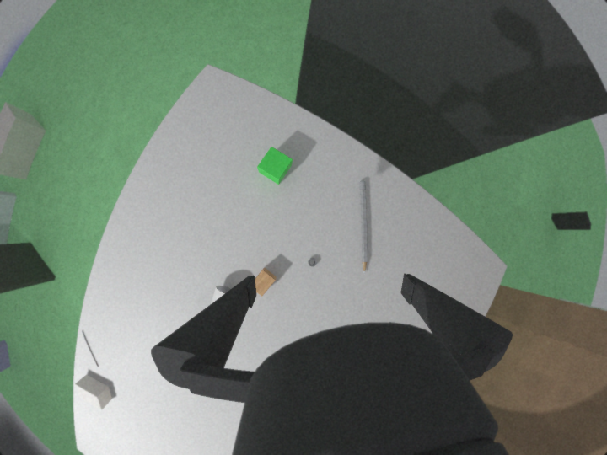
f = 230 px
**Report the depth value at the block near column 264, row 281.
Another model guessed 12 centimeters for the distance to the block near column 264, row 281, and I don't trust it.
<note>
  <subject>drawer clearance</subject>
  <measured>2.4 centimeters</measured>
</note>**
25.5 centimeters

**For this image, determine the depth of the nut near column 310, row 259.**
27.5 centimeters

